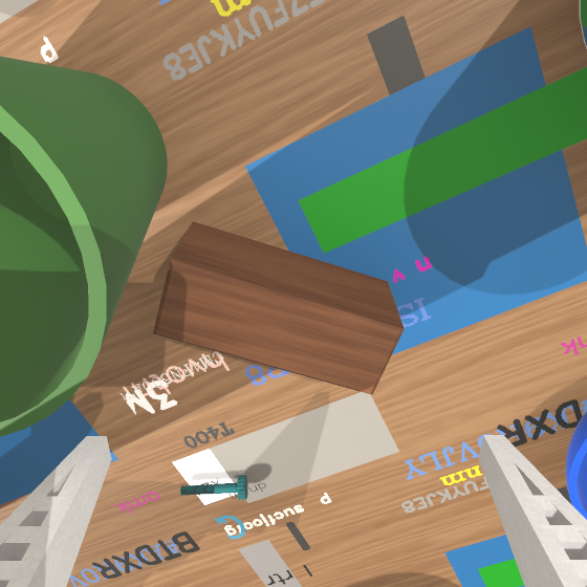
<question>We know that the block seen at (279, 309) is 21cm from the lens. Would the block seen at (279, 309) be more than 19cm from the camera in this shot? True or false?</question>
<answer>True.</answer>
